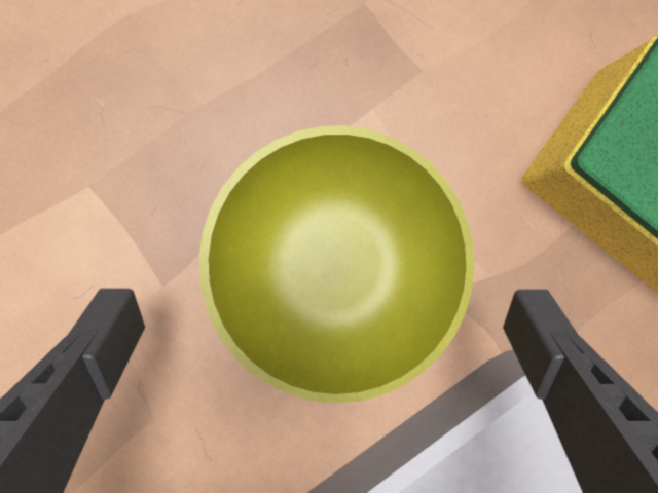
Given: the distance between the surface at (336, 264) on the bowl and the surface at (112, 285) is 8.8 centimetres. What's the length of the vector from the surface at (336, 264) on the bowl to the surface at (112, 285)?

8.8 centimetres

